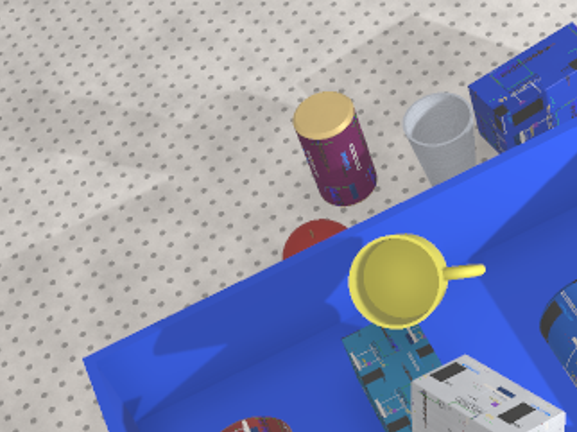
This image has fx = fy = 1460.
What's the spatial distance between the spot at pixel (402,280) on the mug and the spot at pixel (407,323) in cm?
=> 10 centimeters
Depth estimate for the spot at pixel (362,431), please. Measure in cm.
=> 141 centimeters
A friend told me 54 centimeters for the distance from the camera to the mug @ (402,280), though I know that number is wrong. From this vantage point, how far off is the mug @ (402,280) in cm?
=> 138 centimeters
